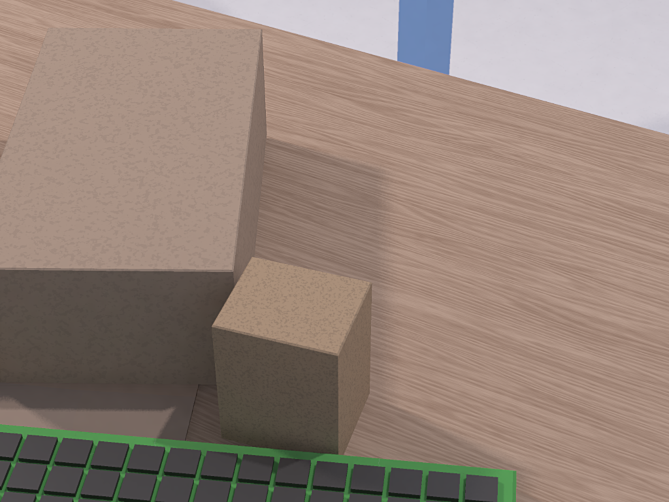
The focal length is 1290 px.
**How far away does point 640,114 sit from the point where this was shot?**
239.1 cm

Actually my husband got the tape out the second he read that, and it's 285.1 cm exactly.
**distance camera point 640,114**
285.1 cm

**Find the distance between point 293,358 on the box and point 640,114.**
223.8 cm

